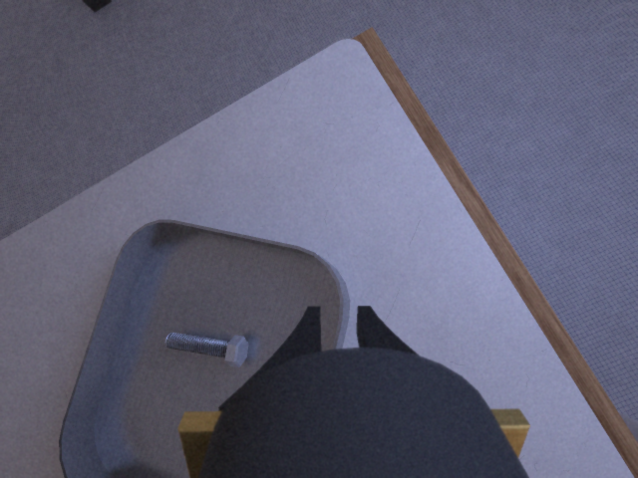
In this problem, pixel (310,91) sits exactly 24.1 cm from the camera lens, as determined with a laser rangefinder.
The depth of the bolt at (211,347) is 20.3 cm.
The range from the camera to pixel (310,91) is 24.1 cm.
